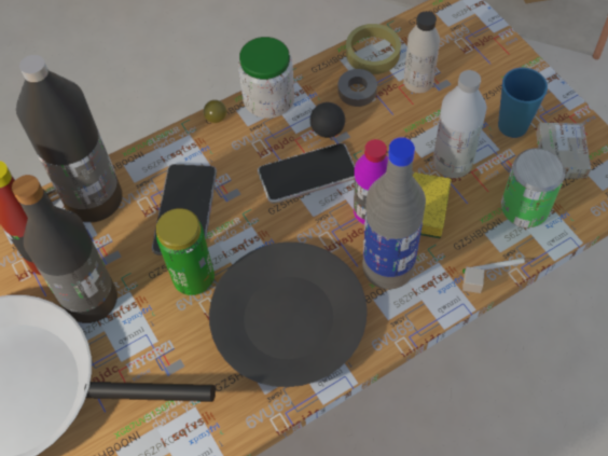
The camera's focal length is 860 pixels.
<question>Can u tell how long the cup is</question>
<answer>about 0.4 ft</answer>
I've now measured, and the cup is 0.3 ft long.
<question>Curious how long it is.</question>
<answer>0.3 ft</answer>
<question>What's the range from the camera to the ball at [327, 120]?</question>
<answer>about 3.6 ft</answer>
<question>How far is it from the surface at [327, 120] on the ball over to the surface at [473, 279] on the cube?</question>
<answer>about 0.9 ft</answer>
